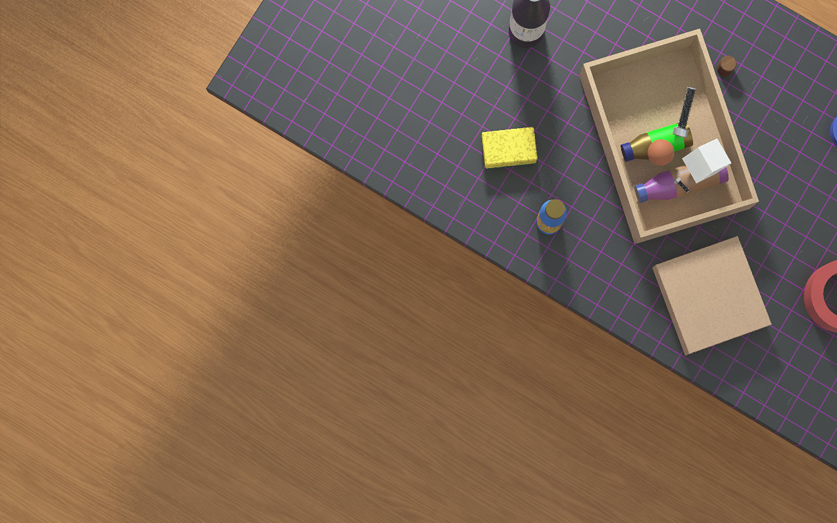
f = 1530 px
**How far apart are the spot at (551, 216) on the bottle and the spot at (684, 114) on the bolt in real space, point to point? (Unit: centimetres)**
~29 centimetres

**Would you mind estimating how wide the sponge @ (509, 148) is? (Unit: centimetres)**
~6 centimetres

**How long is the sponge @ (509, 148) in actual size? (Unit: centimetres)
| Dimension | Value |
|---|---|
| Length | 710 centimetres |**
Roughly 9 centimetres. The 710 centimetres figure must have the wrong number or unit.

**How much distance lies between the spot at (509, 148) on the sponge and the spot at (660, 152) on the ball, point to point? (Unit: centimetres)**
~25 centimetres

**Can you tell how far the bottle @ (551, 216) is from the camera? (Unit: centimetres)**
~240 centimetres

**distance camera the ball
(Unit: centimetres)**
~247 centimetres

